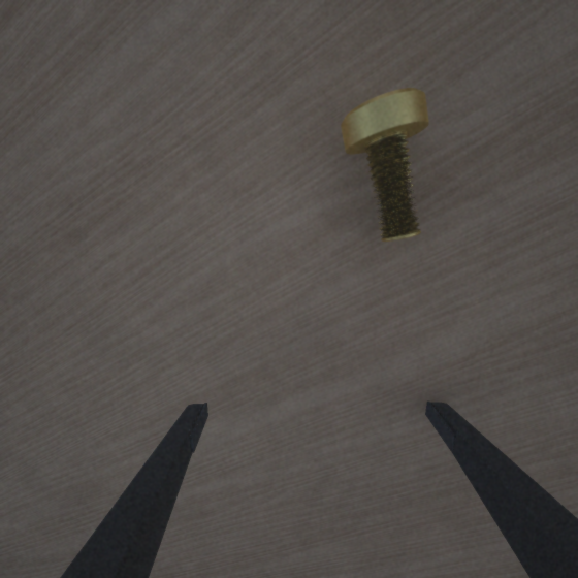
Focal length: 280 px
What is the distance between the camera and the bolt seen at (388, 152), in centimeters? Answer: about 6.4cm
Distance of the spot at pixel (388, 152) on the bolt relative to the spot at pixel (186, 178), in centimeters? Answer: about 6cm
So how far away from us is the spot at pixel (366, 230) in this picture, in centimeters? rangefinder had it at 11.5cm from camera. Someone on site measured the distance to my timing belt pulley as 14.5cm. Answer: 11.5cm
